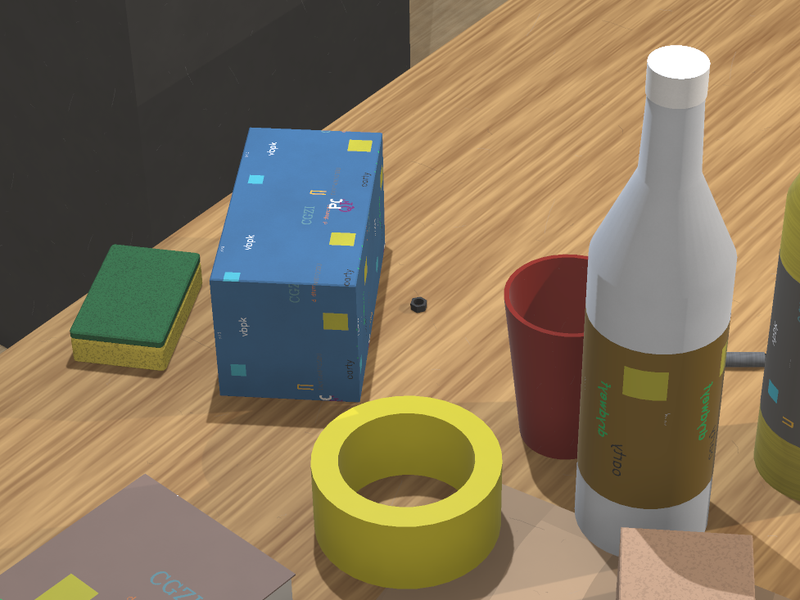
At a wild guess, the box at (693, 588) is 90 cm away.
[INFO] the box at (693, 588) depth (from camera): 106.4 cm
